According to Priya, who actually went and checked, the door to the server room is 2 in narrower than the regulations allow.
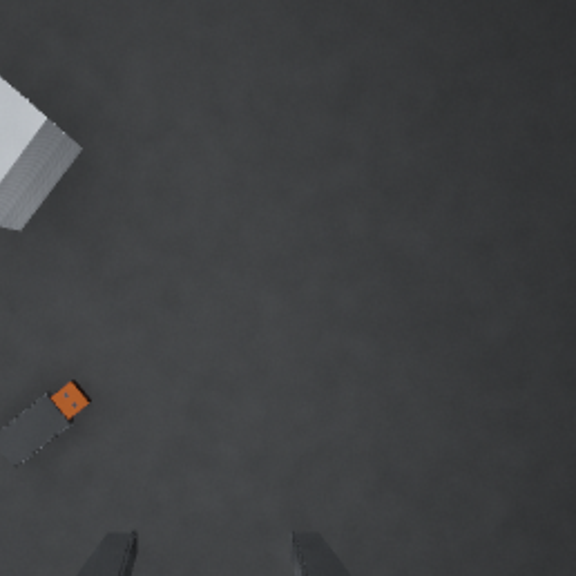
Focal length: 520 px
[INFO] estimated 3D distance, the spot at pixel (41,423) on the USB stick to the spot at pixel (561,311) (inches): 9
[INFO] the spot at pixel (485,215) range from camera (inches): 9
